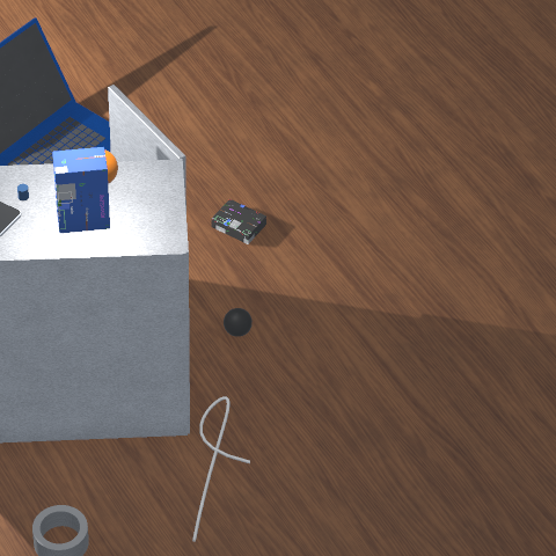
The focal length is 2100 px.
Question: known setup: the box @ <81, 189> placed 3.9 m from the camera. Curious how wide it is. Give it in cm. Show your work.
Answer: Depth = 390.0 cm (from the question)
Edges: (56, 192), (108, 188)
Size in the image = √((108 − 56)² + (192 − 188)²) = 52 px
Actual size = depth × size in the image ÷ focal length = 390.0 × 52 ÷ 2100 = 9.7 cm
